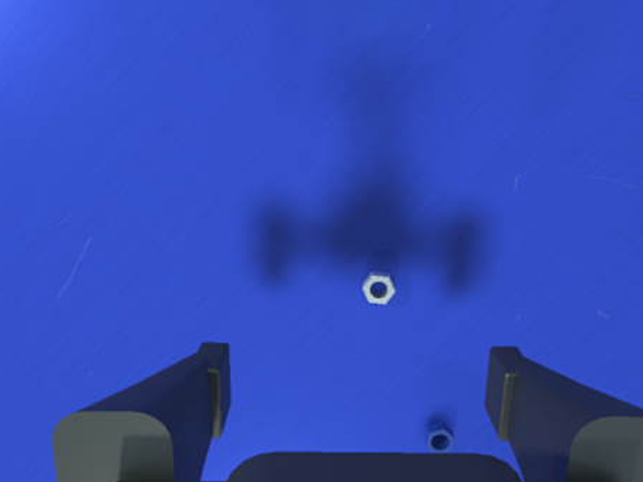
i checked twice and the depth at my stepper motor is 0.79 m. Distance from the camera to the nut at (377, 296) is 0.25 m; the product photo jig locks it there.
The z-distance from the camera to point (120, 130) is 0.244 m.
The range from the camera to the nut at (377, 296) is 0.25 m.
